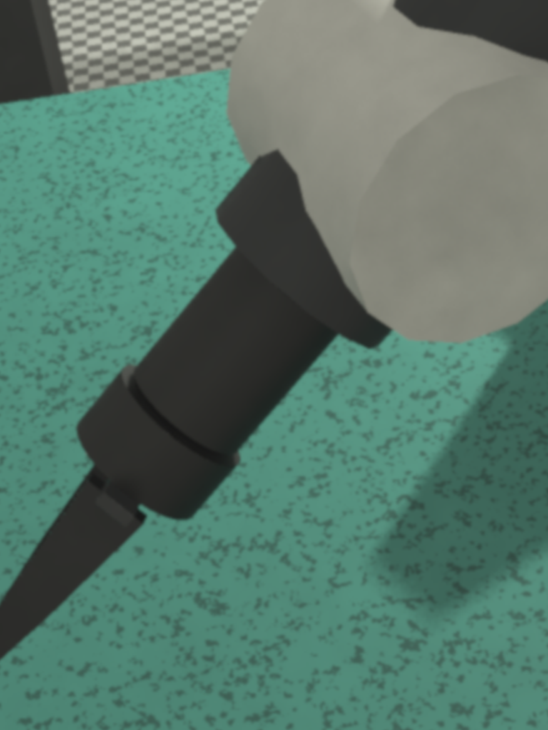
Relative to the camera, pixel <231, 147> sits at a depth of 117.9 cm.
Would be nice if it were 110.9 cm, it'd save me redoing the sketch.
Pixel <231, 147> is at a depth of 117.9 cm.
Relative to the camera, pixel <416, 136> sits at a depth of 48.4 cm.
